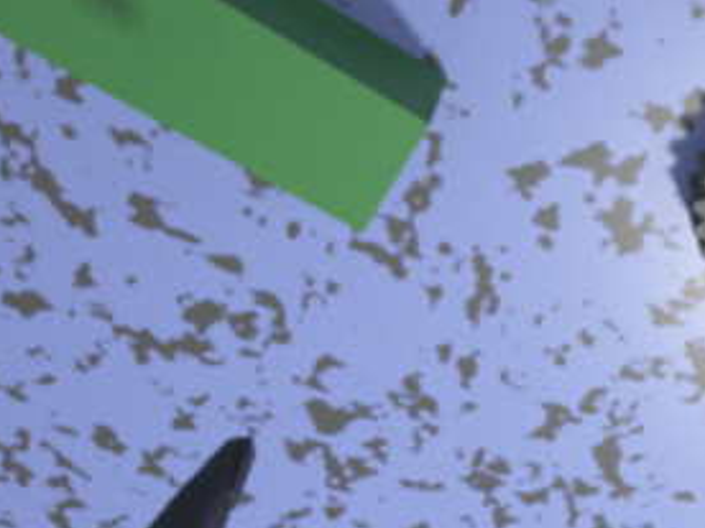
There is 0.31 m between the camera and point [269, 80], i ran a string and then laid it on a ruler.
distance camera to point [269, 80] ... 0.31 m
